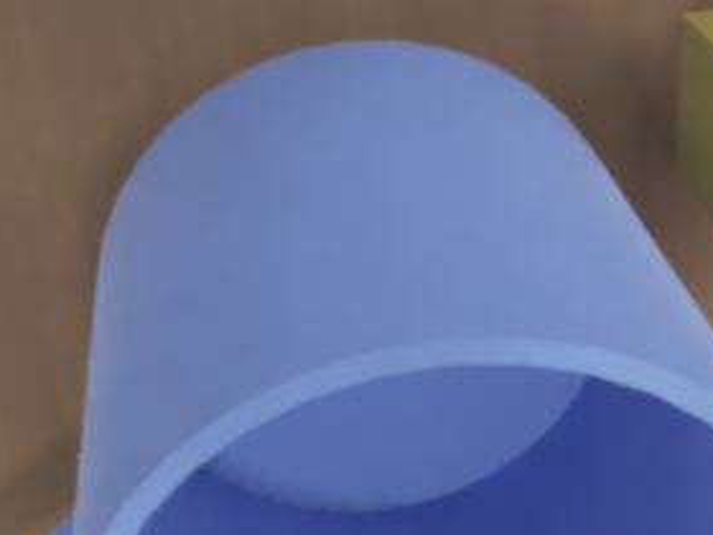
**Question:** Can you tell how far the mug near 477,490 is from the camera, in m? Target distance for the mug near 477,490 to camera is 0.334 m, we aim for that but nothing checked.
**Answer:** about 0.272 m

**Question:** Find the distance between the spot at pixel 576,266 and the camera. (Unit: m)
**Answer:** about 0.175 m

